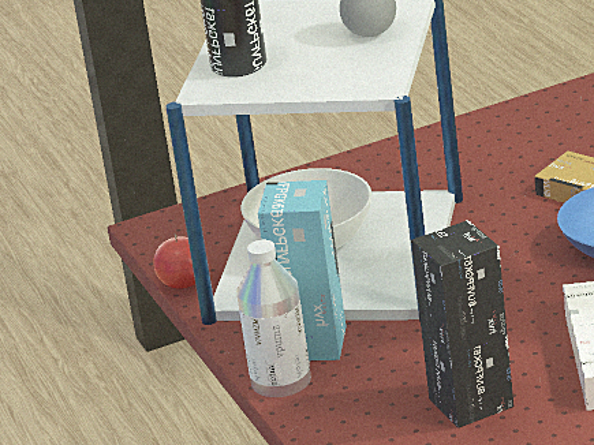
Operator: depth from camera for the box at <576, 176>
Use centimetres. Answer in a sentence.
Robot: The distance from the camera to the box at <576, 176> is 284 centimeters.
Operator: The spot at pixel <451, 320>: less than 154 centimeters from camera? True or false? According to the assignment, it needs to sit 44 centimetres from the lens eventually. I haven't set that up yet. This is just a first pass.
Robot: False
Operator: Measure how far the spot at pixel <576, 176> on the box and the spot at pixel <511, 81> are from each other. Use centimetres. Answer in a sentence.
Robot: A straight line from the spot at pixel <576, 176> on the box to the spot at pixel <511, 81> would be 225 centimeters long.
